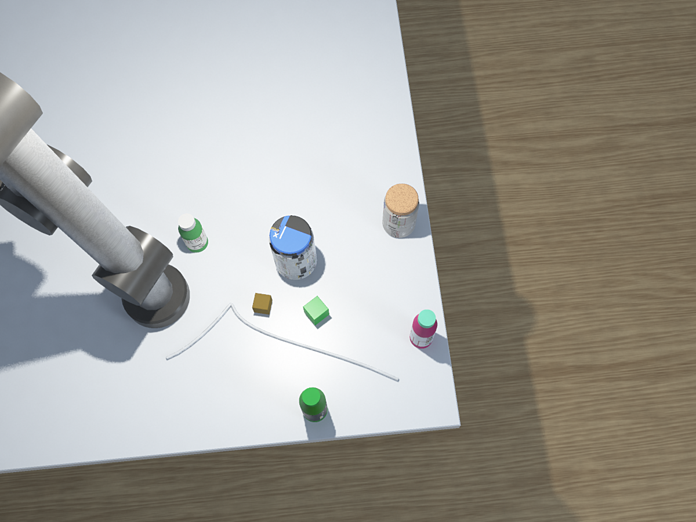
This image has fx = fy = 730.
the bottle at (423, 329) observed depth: 50 inches
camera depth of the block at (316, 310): 53 inches
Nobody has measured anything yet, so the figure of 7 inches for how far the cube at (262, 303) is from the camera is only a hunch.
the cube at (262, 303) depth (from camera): 54 inches
